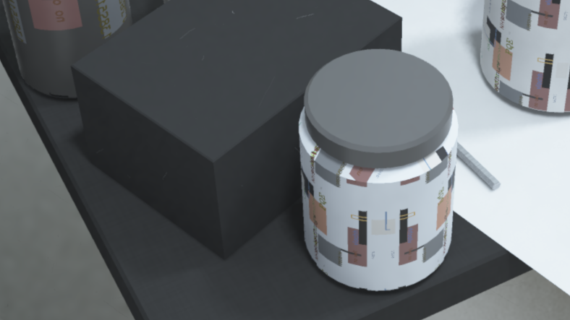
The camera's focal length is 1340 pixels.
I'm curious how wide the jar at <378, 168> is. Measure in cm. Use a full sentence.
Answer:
Width-wise, the jar at <378, 168> comes in at 7.8 cm.
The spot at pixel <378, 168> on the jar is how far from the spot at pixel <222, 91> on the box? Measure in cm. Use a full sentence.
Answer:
Measured point to point, the spot at pixel <222, 91> on the box and the spot at pixel <378, 168> on the jar are 11 cm apart.
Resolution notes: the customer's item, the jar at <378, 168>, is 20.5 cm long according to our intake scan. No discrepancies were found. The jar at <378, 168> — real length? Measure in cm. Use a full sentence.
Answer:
The true length of the jar at <378, 168>, not its pixel size, is 20.5 cm.
